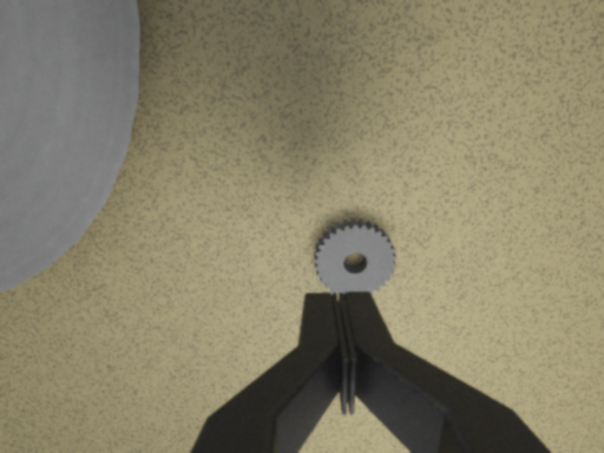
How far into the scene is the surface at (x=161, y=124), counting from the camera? The surface at (x=161, y=124) sits 15.4 cm from the camera.
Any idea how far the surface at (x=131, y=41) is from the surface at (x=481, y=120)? The direct distance between the surface at (x=131, y=41) and the surface at (x=481, y=120) works out to 14.1 cm.
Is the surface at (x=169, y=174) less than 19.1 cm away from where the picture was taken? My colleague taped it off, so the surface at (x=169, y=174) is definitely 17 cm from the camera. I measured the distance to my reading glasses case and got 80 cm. yes
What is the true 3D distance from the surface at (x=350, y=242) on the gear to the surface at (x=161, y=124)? Straight-line distance, the surface at (x=350, y=242) on the gear to the surface at (x=161, y=124): 10.4 cm.
